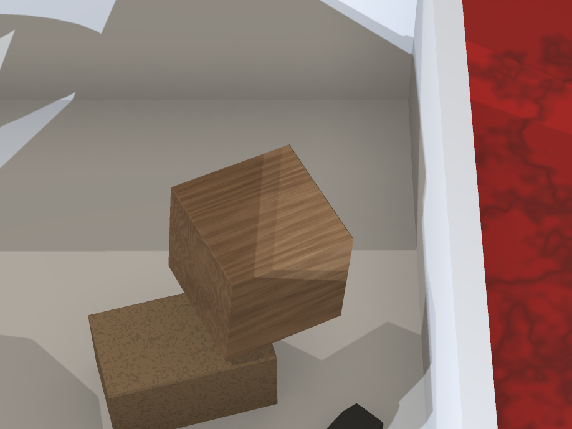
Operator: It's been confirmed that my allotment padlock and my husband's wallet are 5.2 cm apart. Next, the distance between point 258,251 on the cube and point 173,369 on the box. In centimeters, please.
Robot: roughly 6 cm
